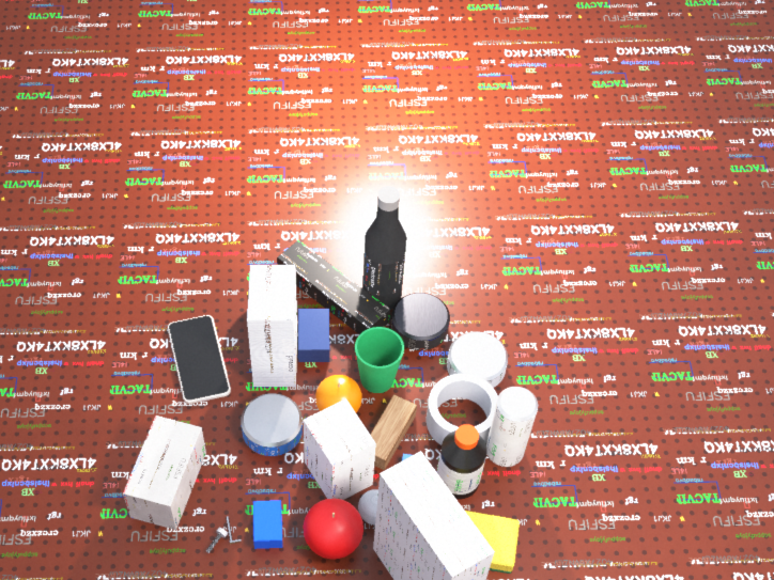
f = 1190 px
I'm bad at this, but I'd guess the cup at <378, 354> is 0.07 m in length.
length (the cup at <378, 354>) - 0.09 m
